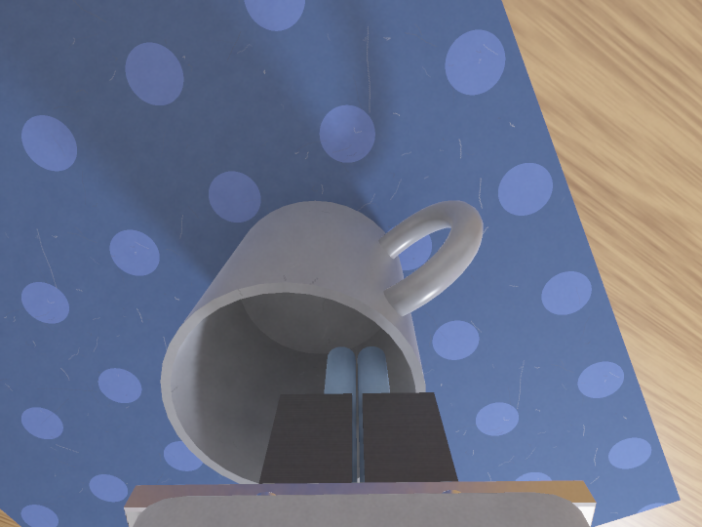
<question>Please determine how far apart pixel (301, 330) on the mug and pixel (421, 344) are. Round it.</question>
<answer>0.06 metres</answer>
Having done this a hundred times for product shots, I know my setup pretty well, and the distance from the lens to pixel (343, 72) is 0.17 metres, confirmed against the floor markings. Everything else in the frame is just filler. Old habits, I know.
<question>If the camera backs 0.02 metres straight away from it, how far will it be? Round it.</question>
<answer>0.19 metres</answer>
